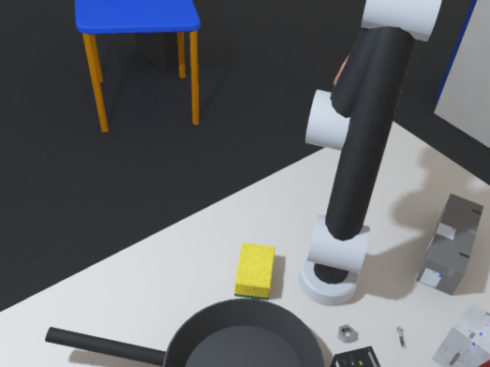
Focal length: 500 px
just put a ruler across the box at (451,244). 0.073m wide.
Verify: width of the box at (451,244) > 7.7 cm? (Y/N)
N
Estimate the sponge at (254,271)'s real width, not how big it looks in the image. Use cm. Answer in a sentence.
The span of the sponge at (254,271) from edge to edge is 5.8 cm.
